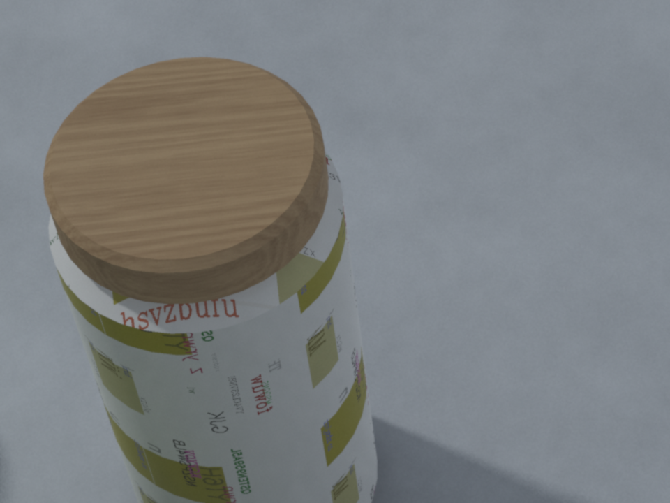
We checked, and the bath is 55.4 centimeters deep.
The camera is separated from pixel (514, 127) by 56.7 centimeters.
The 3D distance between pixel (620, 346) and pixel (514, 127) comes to 9.1 centimeters.
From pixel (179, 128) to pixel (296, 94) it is 2.7 centimeters.
